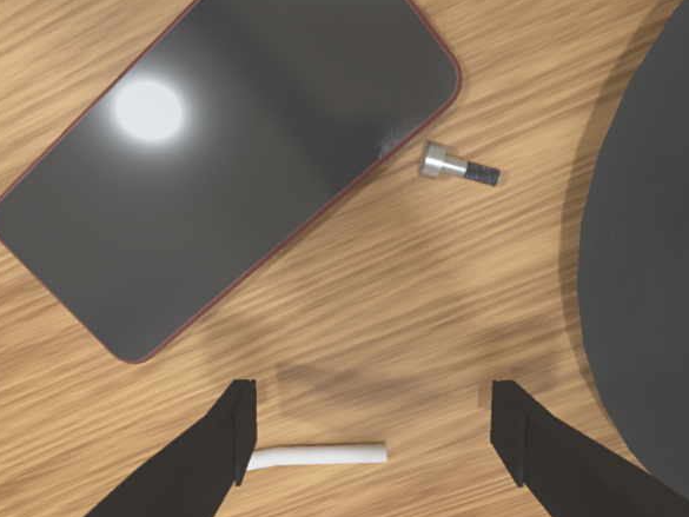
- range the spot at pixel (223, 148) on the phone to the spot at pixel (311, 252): 44 mm
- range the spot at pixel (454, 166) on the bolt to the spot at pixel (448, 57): 32 mm
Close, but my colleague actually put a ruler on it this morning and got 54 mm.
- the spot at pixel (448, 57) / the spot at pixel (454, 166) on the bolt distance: 54 mm
